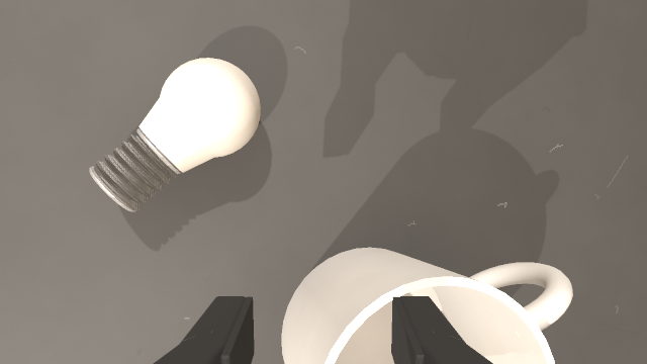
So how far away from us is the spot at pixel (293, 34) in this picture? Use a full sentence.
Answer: The camera sees the spot at pixel (293, 34) at a depth of 8.5 in.
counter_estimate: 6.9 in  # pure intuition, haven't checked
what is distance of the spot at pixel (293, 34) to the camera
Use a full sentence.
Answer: The spot at pixel (293, 34) is at a depth of 8.5 in.
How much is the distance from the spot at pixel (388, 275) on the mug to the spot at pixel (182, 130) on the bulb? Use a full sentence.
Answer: Between the spot at pixel (388, 275) on the mug and the spot at pixel (182, 130) on the bulb, the distance is 3.8 in.
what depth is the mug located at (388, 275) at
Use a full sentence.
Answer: The mug located at (388, 275) is at a depth of 6 in.
